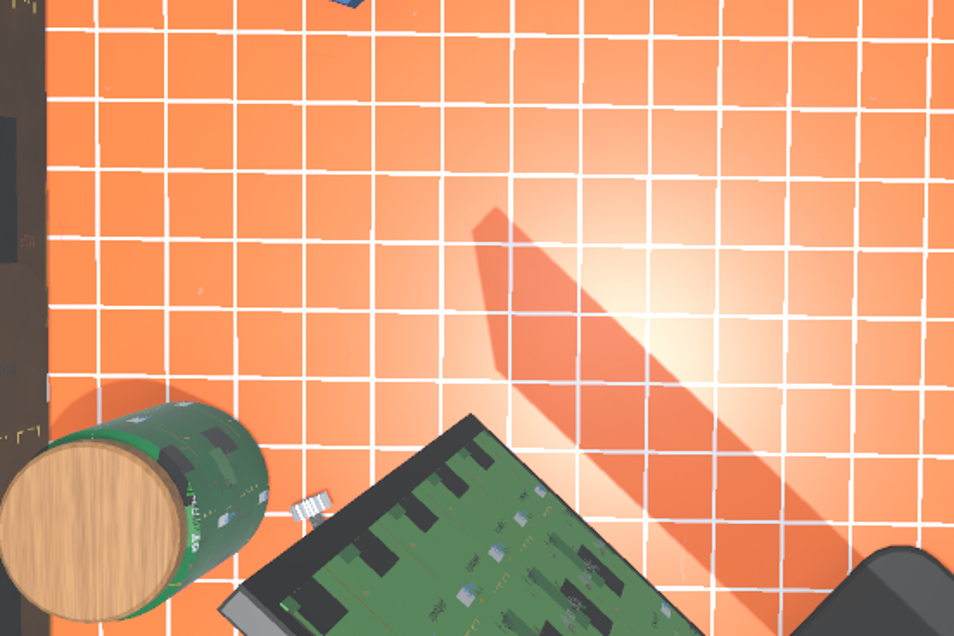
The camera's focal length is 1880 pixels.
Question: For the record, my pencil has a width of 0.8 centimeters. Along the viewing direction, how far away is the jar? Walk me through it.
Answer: Physical size ≈ 7.8 cm
Endpoints: (80, 431), (184, 586)
Apparent size = √((184 - 80)² + (586 - 431)²) = 187 px
Depth = focal length × physical size / apparent size = 1880 × 7.8 / 187 = 78.4 cm
